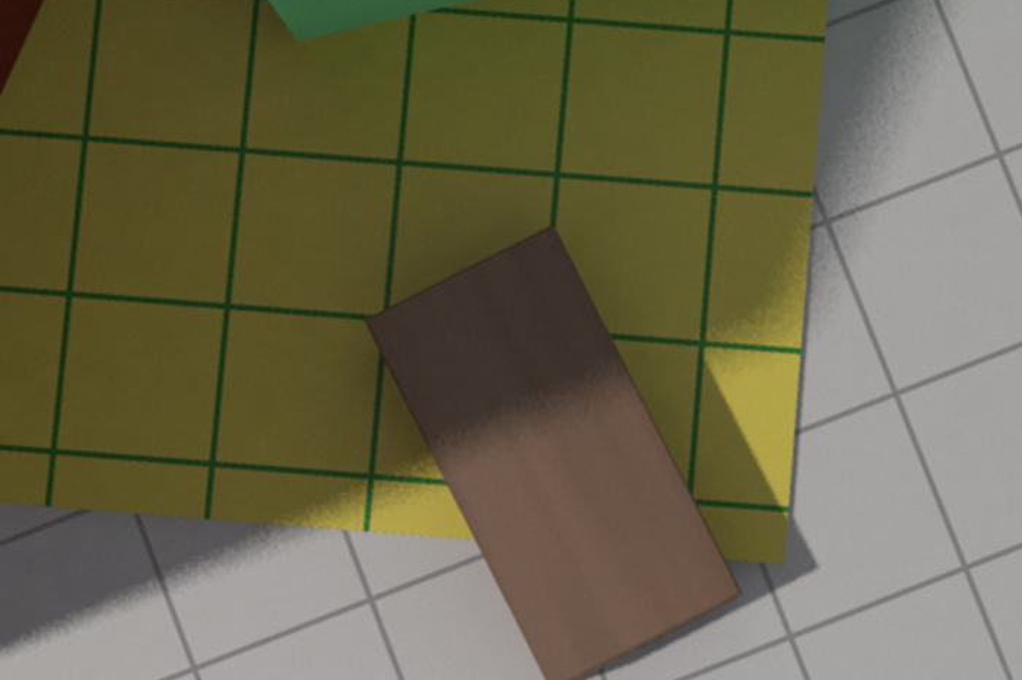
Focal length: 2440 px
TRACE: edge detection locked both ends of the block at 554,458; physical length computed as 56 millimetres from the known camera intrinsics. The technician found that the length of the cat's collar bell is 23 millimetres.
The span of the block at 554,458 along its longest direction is 56 millimetres.
